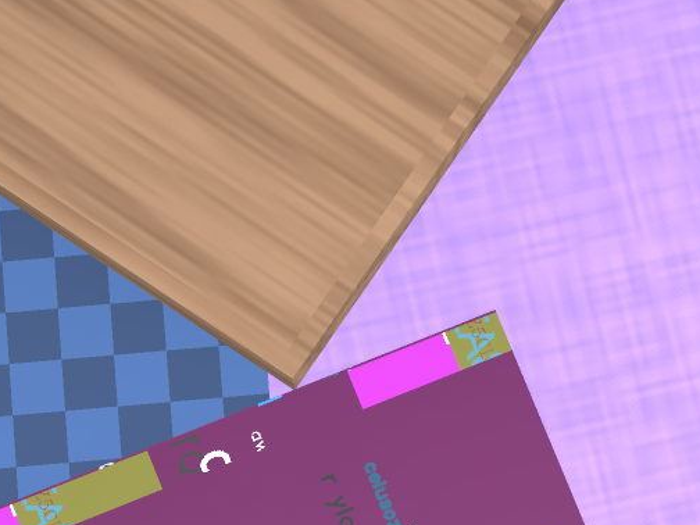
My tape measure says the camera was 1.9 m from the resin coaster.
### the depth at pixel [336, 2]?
about 1.44 m

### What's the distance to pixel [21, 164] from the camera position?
about 1.43 m

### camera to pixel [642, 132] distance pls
about 1.43 m

